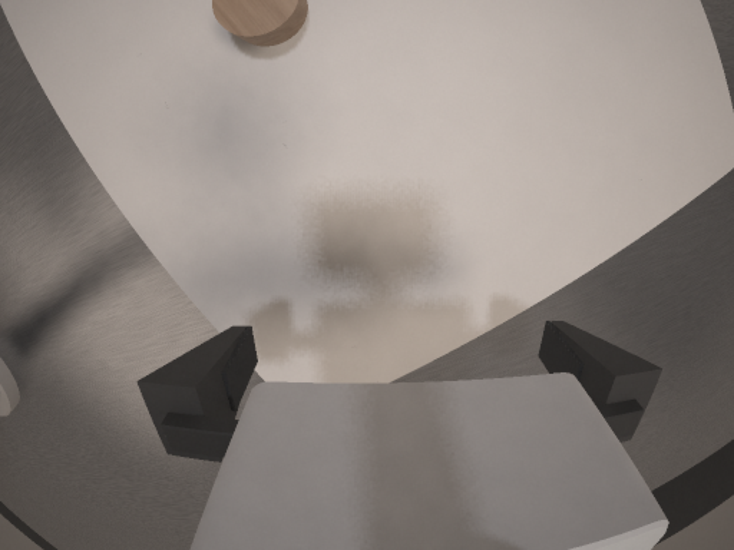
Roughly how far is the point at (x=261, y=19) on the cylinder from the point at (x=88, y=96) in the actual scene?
about 11.7 cm
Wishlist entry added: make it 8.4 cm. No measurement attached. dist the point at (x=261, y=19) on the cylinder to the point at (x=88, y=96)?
about 11.7 cm
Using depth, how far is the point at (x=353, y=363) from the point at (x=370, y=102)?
about 15.3 cm
